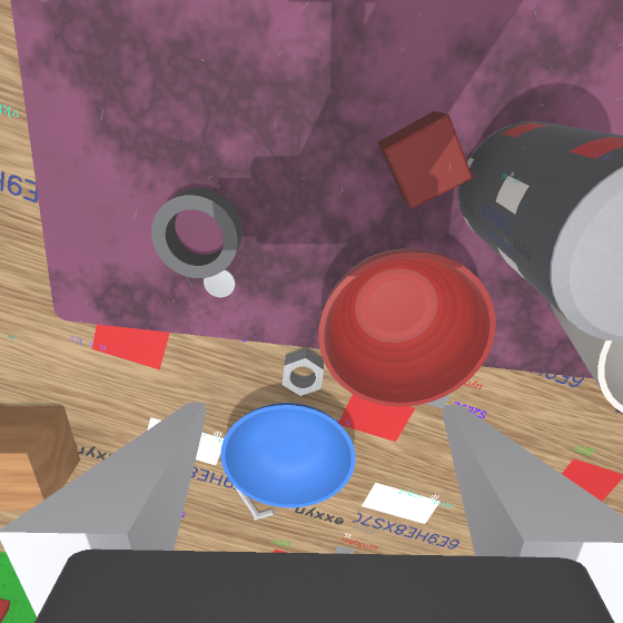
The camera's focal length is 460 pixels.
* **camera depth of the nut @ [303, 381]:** 0.312 meters
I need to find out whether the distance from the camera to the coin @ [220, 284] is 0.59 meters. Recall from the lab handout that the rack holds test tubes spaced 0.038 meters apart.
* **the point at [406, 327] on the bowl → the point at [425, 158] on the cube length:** 0.11 meters
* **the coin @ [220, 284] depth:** 0.284 meters
